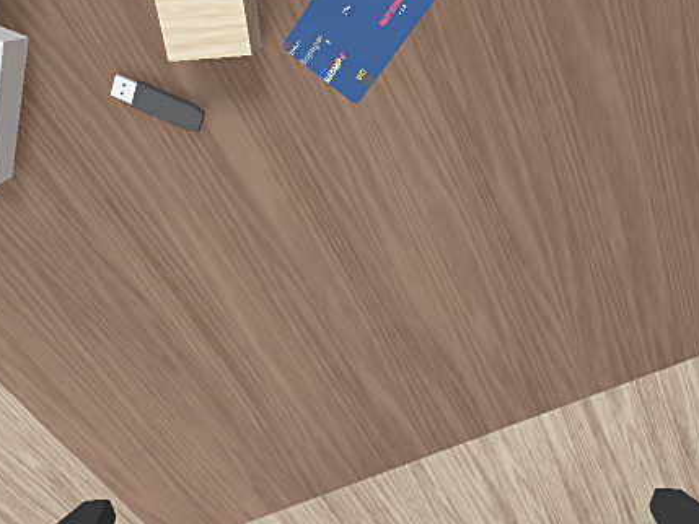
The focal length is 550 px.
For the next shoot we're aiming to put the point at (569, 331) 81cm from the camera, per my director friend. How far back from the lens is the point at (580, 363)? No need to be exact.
42cm.

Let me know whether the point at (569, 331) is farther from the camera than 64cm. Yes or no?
No.

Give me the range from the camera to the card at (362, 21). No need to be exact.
31cm.

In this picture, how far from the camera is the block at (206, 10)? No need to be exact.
27cm.

